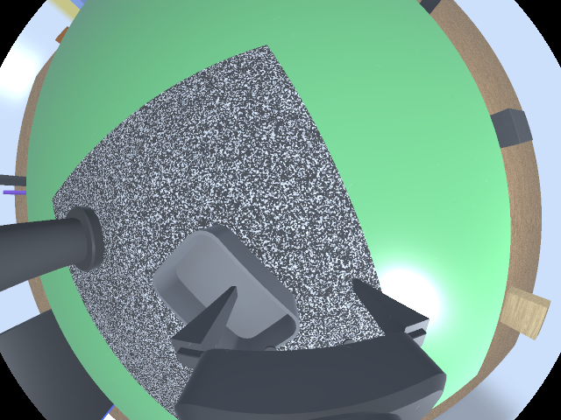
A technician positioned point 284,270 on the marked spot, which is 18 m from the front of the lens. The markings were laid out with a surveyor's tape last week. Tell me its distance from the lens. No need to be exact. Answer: 18 m can't be right. It looks like about 18 cm.
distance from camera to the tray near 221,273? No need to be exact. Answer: 17 cm
